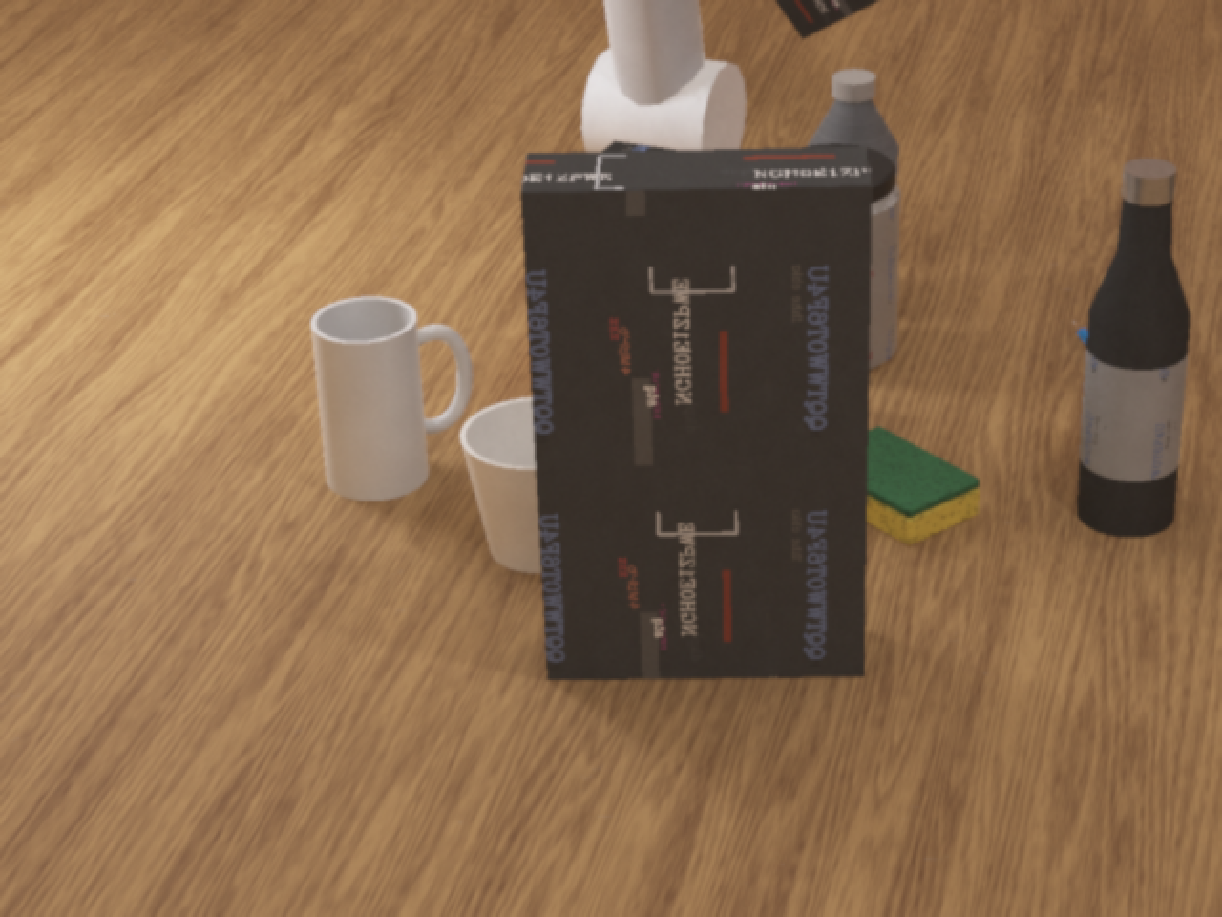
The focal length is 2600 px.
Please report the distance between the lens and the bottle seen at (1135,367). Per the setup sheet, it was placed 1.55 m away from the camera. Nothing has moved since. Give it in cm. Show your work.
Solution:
Distance from the camera ~ 155.0 cm (given)
There's nothing to calculate: the depth is 155.0 cm.
